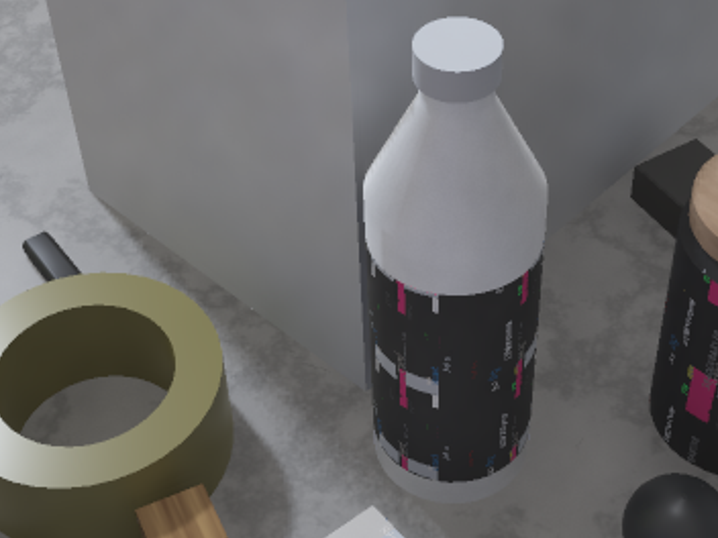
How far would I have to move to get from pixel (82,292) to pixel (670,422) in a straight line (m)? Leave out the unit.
0.258

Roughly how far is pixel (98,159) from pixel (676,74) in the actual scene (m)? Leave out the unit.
0.296

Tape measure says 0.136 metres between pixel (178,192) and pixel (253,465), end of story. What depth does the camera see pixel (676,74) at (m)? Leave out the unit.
0.709

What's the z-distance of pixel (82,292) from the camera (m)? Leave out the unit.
0.612

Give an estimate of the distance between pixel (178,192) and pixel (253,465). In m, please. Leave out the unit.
0.136

